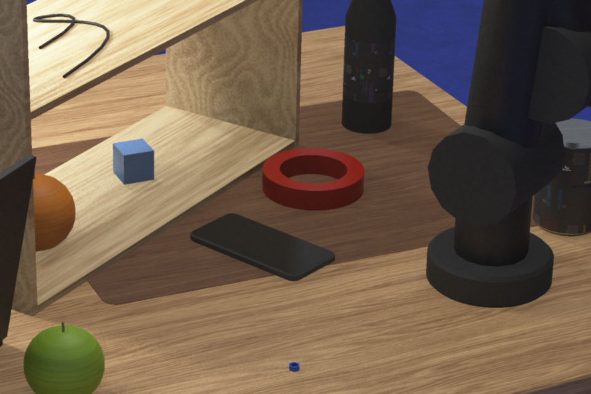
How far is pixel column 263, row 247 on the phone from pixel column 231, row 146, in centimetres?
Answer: A straight line from pixel column 263, row 247 on the phone to pixel column 231, row 146 would be 26 cm long.
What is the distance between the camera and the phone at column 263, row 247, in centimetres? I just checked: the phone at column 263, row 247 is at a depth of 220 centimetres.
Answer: The camera is separated from the phone at column 263, row 247 by 220 cm.
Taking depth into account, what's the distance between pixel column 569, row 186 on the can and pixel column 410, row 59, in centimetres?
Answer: Between pixel column 569, row 186 on the can and pixel column 410, row 59, the distance is 280 cm.
